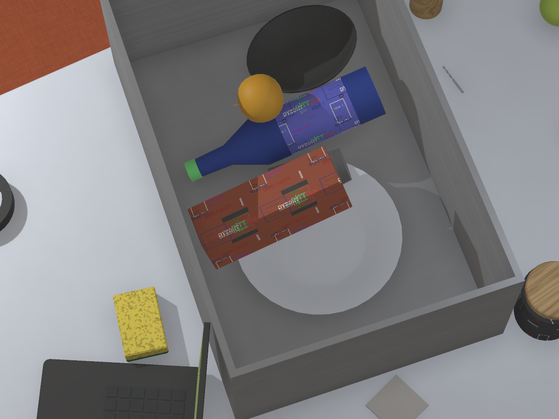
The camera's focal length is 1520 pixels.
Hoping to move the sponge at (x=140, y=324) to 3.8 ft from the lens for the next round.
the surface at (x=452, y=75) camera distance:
7.6 ft.
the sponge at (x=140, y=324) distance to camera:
7 ft.
